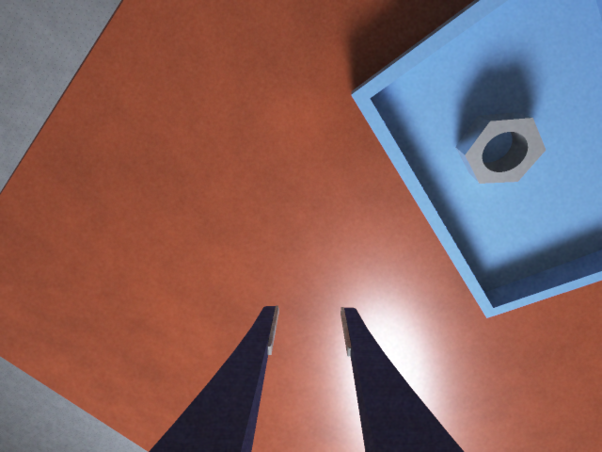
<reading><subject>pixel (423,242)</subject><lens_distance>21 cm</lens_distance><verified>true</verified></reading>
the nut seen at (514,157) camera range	16 cm.
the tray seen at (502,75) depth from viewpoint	15 cm.
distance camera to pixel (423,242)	21 cm.
